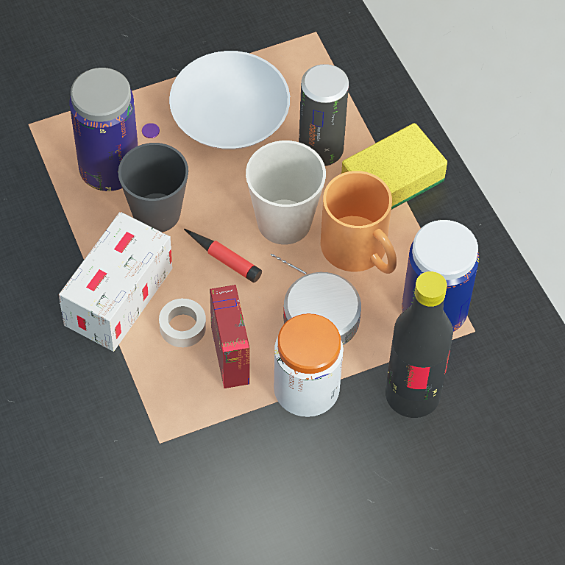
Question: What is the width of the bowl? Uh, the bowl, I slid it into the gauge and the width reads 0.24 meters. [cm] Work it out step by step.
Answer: Actual size = 24.0 cm (as stated)
Answer: 24.0 cm
